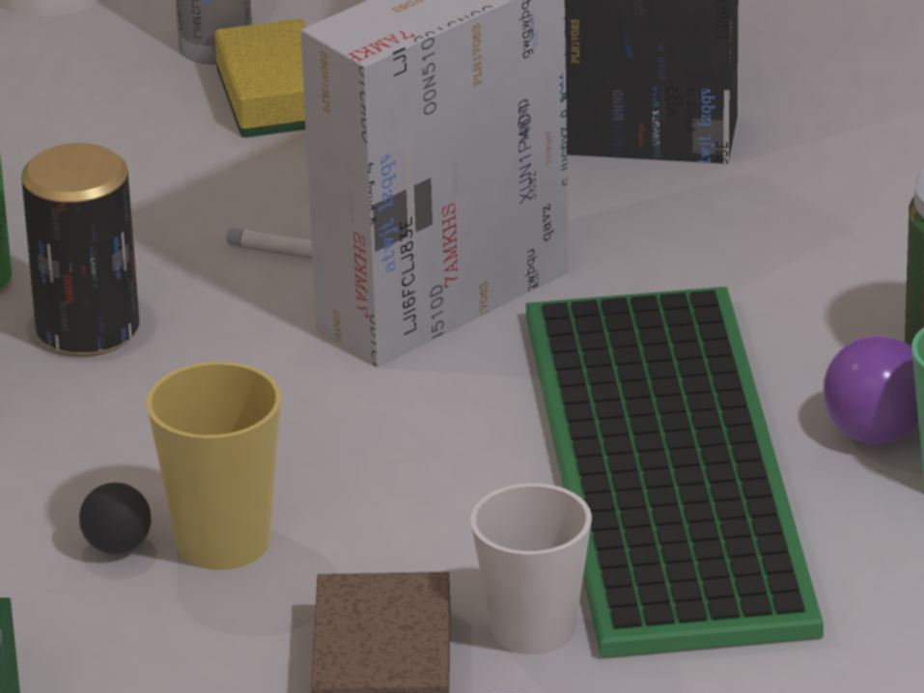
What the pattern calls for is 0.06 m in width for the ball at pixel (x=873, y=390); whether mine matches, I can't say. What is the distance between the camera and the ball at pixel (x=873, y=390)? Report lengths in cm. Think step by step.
Real size ≈ 5.6 cm
Edges: (824, 394), (914, 386)
Size in the image = √((914 - 824)² + (394 - 386)²) = 90 px
Focal length ≈ 4740 px
Depth = focal length · real size / size in the image = 4740 · 5.6 / 90 = 294.9 cm
